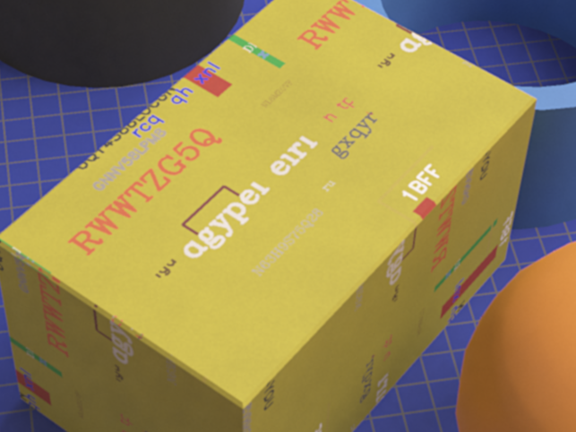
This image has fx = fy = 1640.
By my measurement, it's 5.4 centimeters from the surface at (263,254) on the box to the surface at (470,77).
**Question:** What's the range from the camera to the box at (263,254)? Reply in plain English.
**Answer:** 26.1 centimeters from the camera.

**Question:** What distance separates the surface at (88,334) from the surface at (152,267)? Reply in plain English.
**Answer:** Straight line: 1.5 centimeters.

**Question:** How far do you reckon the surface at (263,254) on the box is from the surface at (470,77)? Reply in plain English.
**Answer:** It's 5.4 centimeters, as stated.

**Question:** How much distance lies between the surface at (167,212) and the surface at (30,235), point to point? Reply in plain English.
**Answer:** 2.2 centimeters

